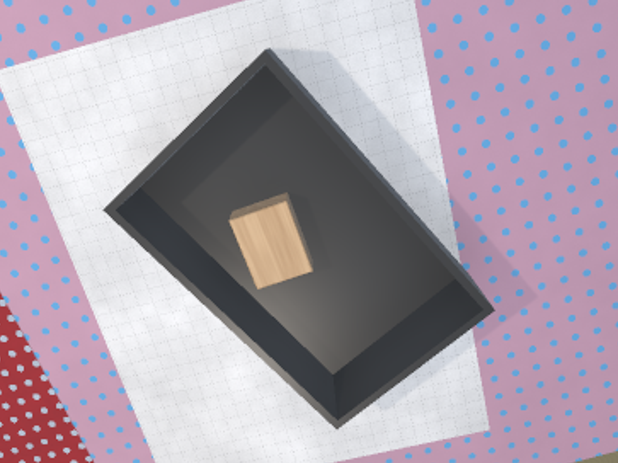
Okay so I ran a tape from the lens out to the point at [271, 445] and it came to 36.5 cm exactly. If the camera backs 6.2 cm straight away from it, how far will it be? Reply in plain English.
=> That would be 42.7 cm.
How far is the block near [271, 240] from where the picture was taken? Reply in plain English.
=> Depth: 30.3 cm.
